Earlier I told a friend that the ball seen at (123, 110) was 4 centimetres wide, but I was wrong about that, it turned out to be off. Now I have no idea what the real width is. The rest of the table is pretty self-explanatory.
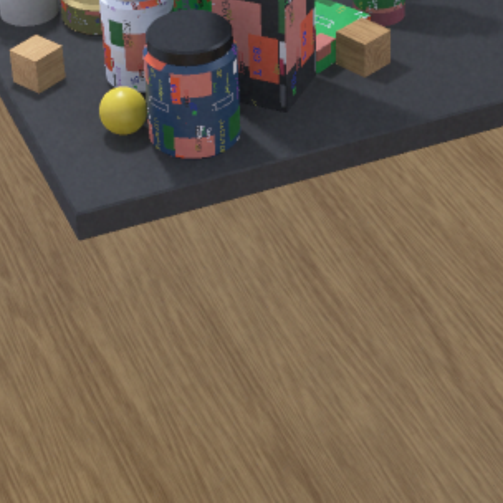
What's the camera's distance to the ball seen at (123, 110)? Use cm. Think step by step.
Actual size ~ 3.9 cm
Edge pixels: (103, 101), (143, 121)
Size in the image = sqrt((143 - 103)**2 + (121 - 101)**2) = 45 px
Focal length ~ 1630 px
Depth = focal length * actual size / size in the image = 1630 * 3.9 / 45 = 141.3 cm
